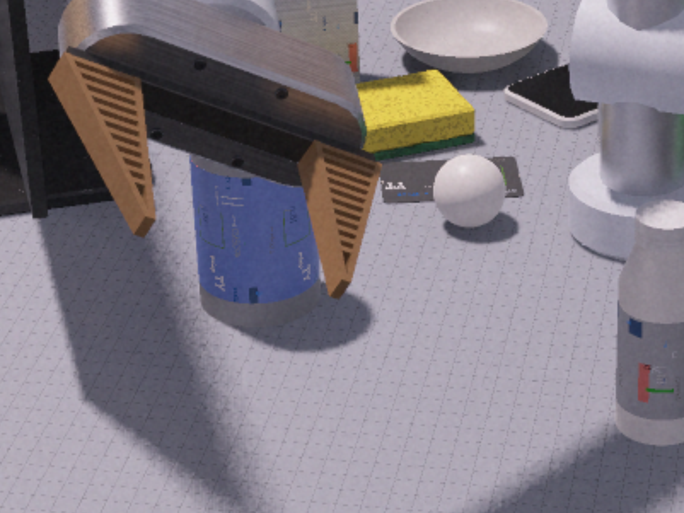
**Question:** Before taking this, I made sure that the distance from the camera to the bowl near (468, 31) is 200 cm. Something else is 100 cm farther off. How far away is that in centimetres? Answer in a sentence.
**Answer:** That comes to 300 cm.

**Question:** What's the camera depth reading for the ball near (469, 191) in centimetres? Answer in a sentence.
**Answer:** The distance between the lens and the ball near (469, 191) is 166.3 cm.

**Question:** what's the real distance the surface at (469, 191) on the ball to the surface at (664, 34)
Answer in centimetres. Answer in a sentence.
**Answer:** The distance from the surface at (469, 191) on the ball to the surface at (664, 34) is 19.3 cm.

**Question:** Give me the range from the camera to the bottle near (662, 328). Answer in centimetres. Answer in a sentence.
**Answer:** Measured from the camera, the bottle near (662, 328) is 139.1 cm away.

